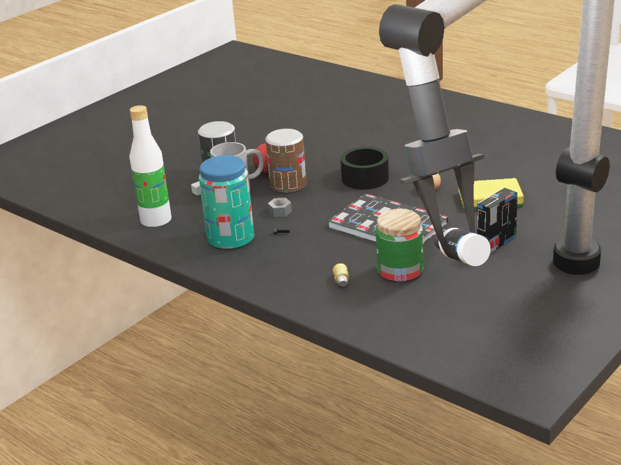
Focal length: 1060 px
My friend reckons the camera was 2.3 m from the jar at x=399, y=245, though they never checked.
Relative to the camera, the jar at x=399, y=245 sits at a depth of 1.8 m.
